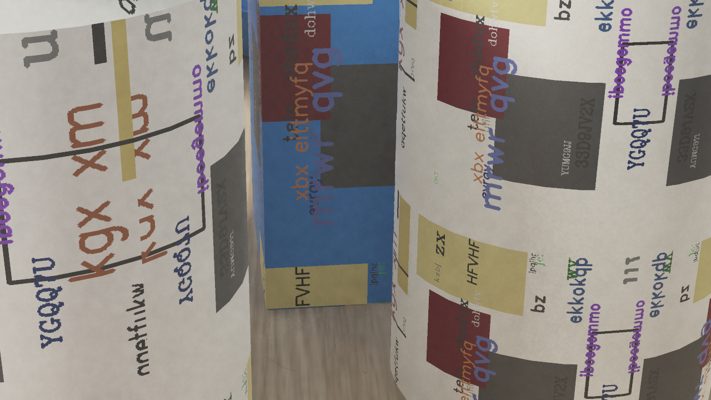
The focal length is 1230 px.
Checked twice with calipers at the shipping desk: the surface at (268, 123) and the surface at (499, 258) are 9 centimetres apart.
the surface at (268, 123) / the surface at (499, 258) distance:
9 centimetres.
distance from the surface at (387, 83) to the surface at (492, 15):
8.6 centimetres.
